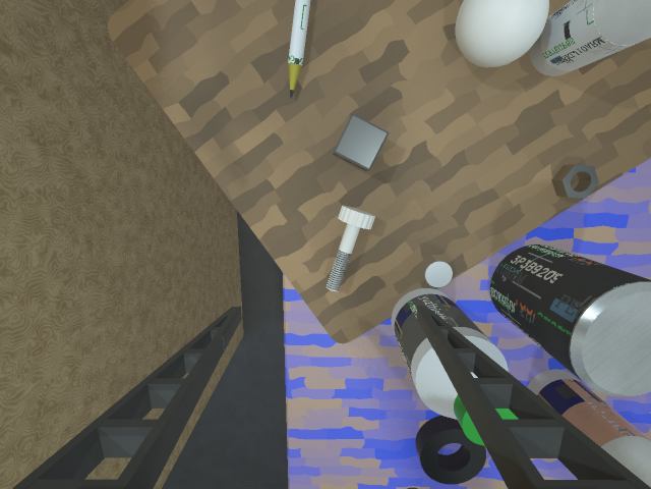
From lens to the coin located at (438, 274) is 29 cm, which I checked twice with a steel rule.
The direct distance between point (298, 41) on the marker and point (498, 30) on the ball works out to 13.5 cm.
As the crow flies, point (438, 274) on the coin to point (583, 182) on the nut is 13.5 cm.
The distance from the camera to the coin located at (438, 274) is 29 cm.
